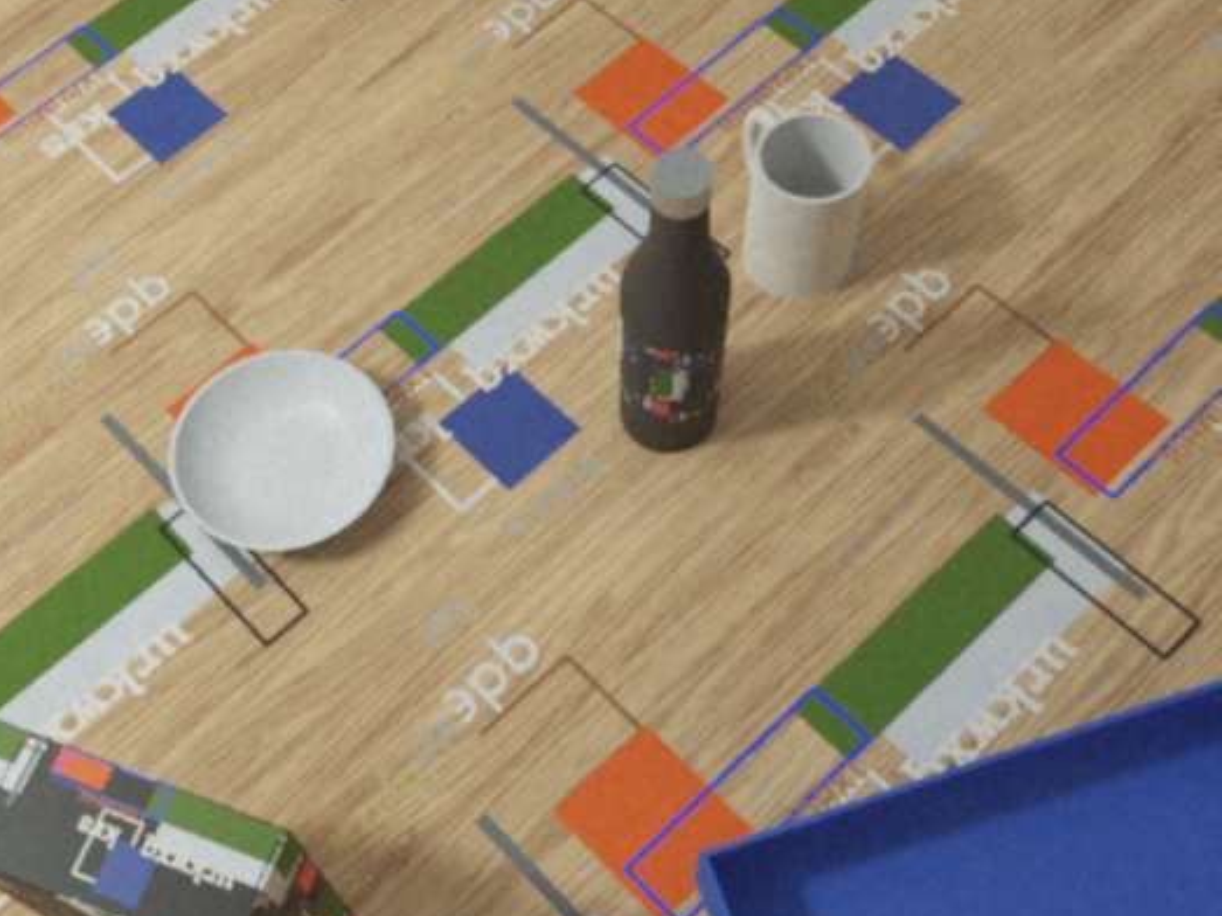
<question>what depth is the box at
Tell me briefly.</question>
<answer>Estimated at 0.638 m.</answer>
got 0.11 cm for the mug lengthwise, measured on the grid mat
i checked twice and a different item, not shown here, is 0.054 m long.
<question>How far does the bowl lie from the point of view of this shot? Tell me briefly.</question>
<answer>It's roughly 0.95 m from the lens.</answer>
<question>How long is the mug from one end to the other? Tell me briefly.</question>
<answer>0.11 cm can't be right. It looks like about 0.114 m.</answer>
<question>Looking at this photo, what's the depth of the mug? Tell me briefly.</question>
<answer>0.908 m from the camera.</answer>
